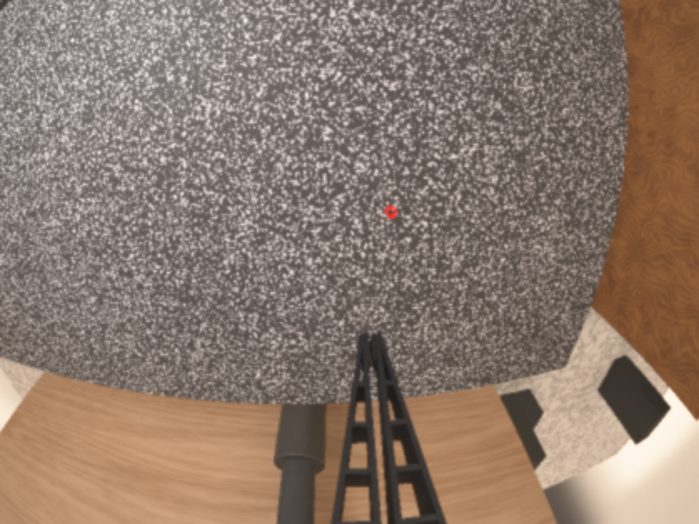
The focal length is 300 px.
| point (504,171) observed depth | 0.258 metres |
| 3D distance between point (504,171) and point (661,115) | 0.422 metres |
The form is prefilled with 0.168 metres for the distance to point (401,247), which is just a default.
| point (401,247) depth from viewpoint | 0.289 metres |
